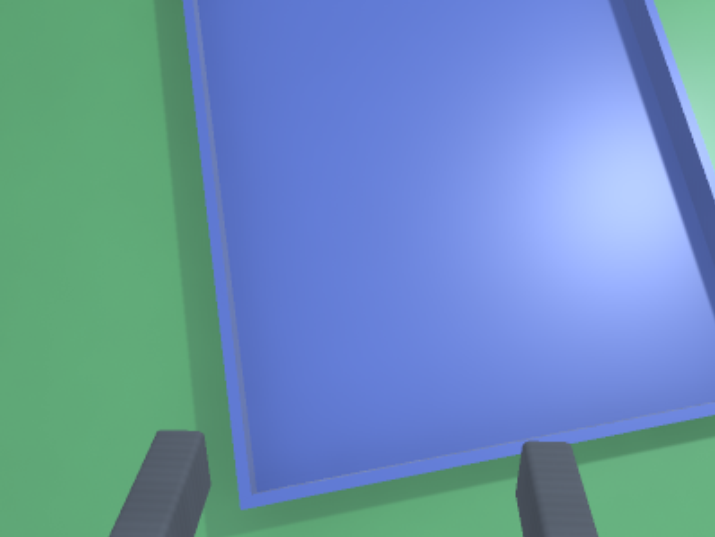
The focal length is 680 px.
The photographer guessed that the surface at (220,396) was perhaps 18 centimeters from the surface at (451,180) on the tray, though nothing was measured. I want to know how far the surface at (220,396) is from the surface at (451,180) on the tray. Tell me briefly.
12.9 centimeters
